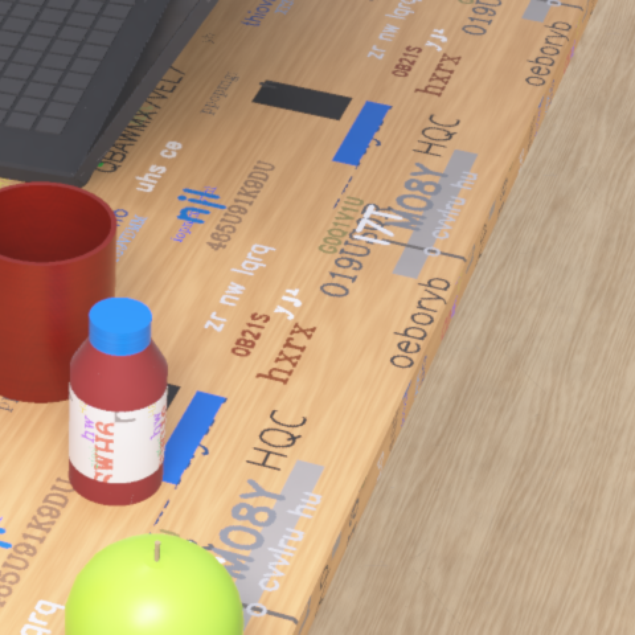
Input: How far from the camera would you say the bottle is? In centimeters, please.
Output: 115.2 centimetres
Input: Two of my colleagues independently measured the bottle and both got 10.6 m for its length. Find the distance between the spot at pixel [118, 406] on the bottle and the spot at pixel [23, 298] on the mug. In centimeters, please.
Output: 9.6 centimetres
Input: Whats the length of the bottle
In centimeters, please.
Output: That 10.6 m doesn't fit this picture. I'd estimate 10.6 centimetres.
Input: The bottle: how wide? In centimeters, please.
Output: 4.6 centimetres
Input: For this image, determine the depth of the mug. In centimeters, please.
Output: 121.6 centimetres
